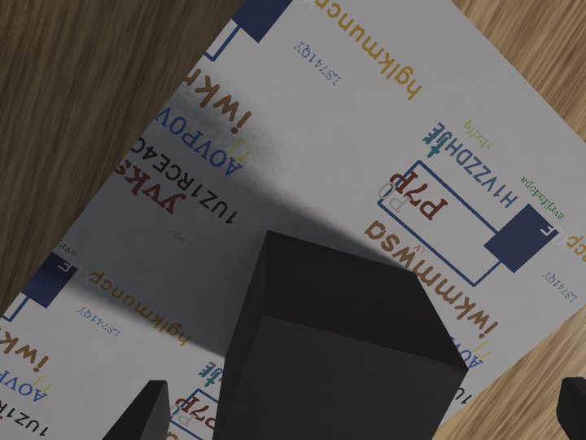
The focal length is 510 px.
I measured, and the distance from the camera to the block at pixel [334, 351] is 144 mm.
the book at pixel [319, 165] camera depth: 189 mm
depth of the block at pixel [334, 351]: 144 mm
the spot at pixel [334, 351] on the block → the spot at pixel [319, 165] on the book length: 73 mm
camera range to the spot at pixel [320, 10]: 170 mm
